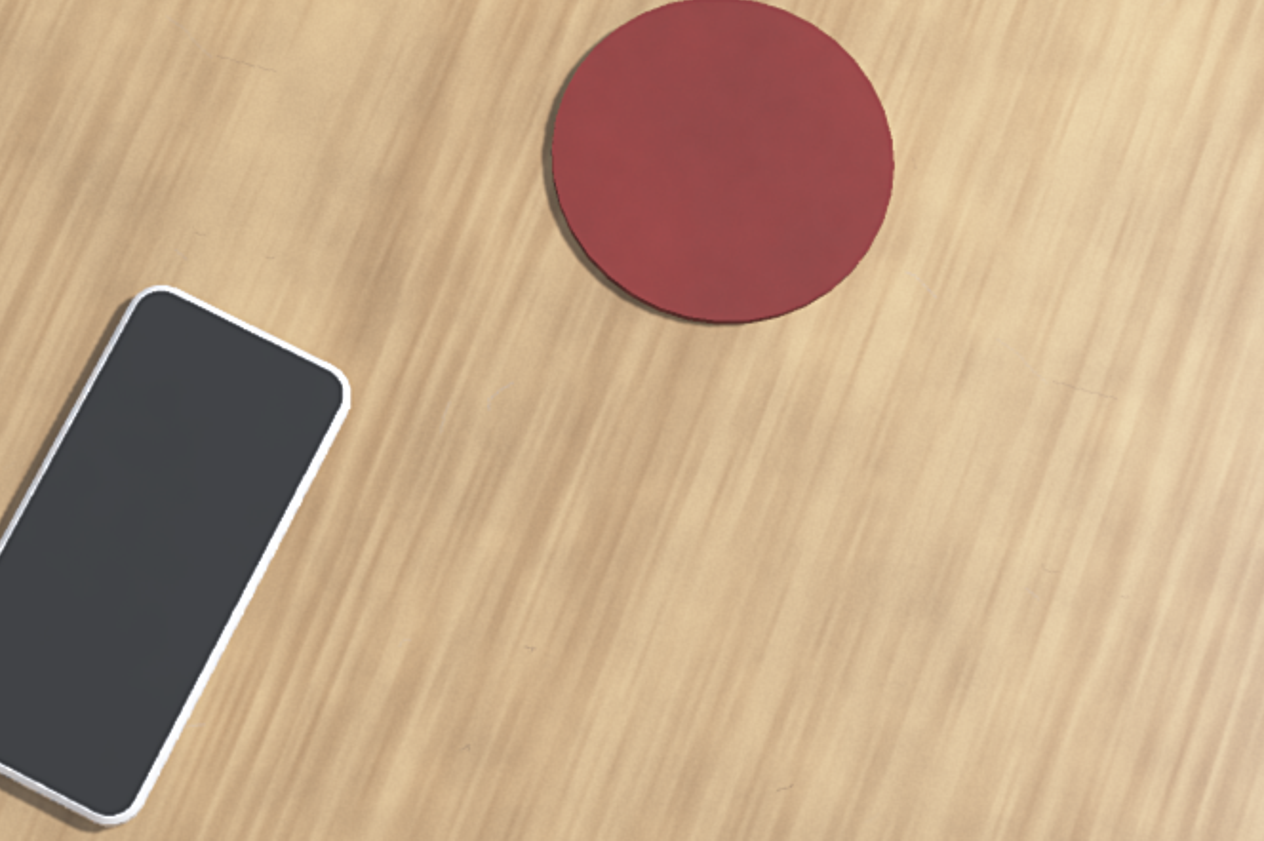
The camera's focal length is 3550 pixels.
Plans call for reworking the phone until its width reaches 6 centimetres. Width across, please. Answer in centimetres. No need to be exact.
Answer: 7 centimetres
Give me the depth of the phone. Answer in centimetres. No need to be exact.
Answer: 104 centimetres
